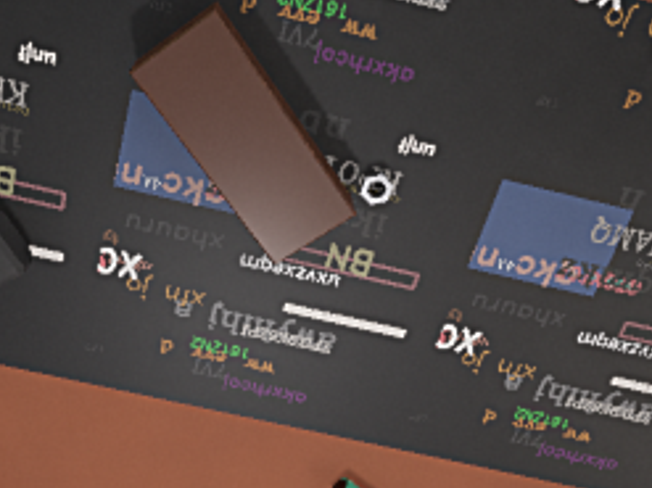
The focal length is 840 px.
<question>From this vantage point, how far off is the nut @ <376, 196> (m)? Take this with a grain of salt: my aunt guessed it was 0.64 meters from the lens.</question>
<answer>approx. 0.394 meters</answer>
